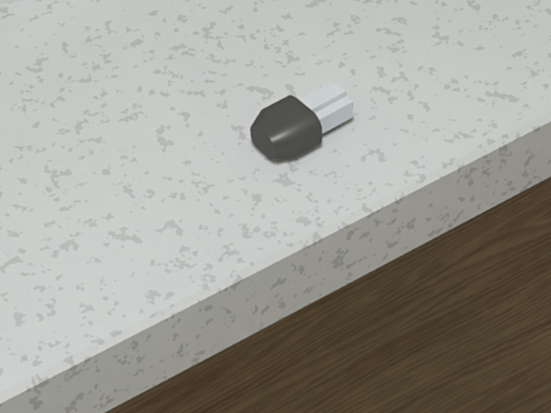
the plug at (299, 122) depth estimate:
58.3 cm.
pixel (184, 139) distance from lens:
59.8 cm.
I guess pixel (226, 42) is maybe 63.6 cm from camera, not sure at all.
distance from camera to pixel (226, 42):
63.2 cm.
